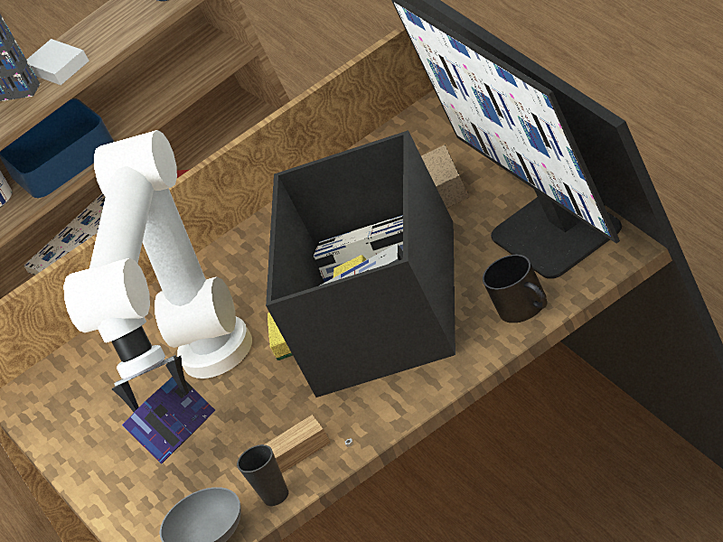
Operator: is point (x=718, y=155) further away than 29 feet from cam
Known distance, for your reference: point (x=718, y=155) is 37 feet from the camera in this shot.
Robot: yes
